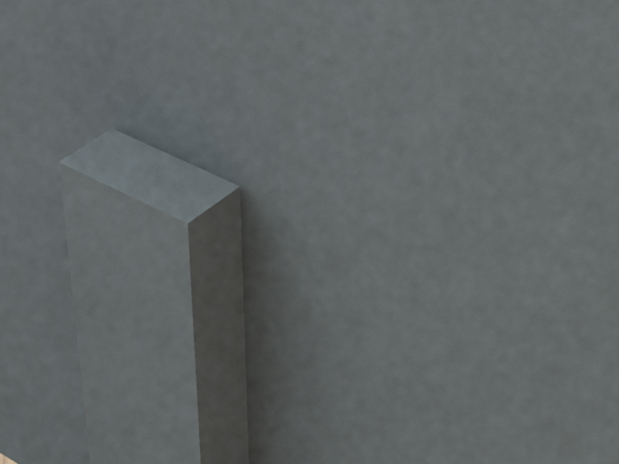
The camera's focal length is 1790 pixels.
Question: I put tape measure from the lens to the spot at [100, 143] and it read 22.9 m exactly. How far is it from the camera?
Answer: It looks closer to 22.9 inches, so I'd double-check that 22.9 m.

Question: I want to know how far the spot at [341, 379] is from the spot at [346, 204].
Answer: 2.7 inches

